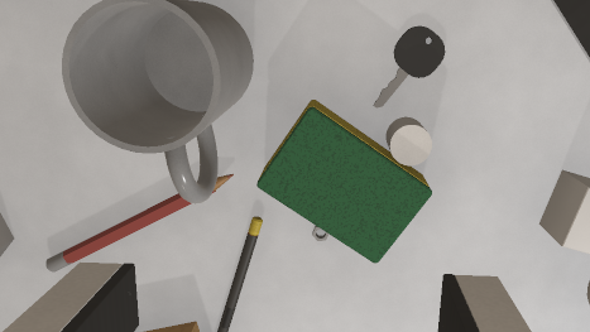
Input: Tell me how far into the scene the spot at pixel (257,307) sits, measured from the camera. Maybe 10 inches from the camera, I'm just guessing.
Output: 14.5 inches
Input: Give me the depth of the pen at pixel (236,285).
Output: 14.1 inches
